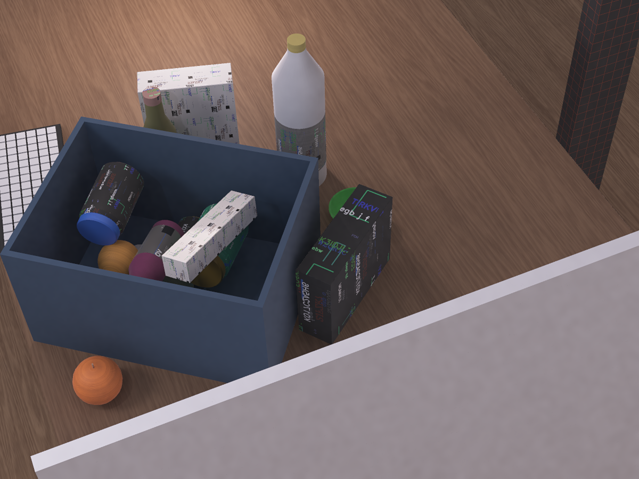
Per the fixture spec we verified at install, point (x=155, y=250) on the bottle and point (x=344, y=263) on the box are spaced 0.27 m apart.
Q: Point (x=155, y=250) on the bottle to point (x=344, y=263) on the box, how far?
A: 0.27 m.
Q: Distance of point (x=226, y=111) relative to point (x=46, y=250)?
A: 0.37 m.
